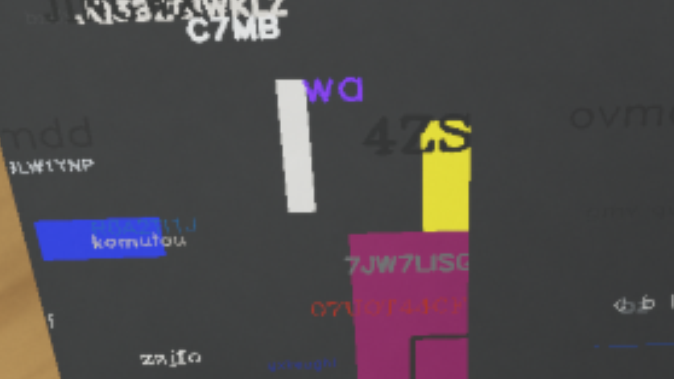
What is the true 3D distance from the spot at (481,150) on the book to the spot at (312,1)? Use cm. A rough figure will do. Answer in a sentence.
The 3D distance between the spot at (481,150) on the book and the spot at (312,1) comes to 3 cm.
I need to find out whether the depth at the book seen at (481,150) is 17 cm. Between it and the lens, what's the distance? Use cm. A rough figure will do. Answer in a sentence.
The distance between the lens and the book seen at (481,150) is 16 cm.
